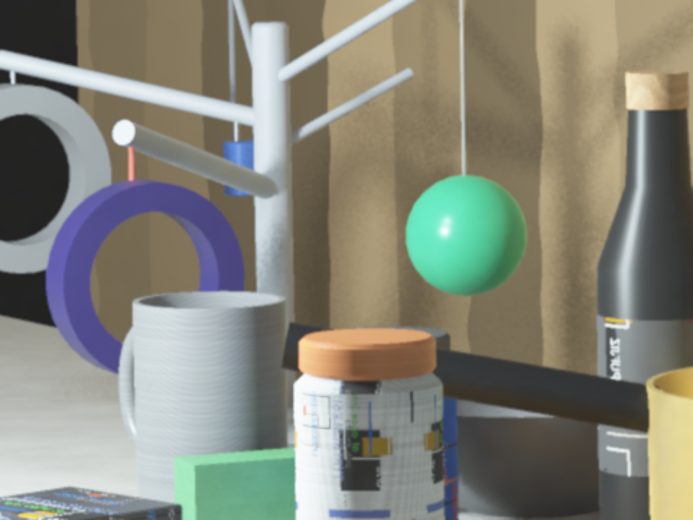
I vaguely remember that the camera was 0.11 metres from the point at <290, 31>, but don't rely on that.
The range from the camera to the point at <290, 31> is 3.2 metres.
